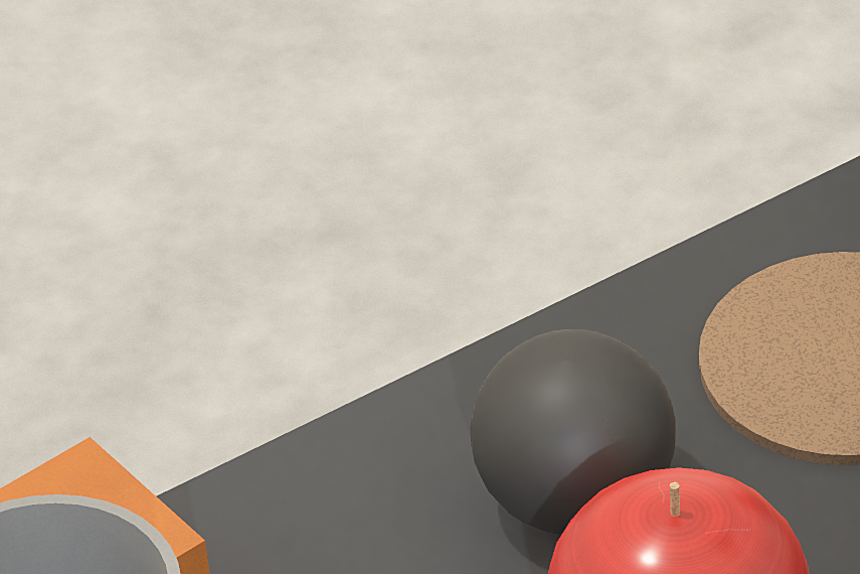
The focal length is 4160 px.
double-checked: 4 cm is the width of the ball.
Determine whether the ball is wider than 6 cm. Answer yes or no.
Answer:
No
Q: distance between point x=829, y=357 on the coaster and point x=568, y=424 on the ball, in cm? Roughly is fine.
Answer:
8
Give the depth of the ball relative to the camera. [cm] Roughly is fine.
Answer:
81
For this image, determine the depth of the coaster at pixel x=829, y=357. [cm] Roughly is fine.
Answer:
87
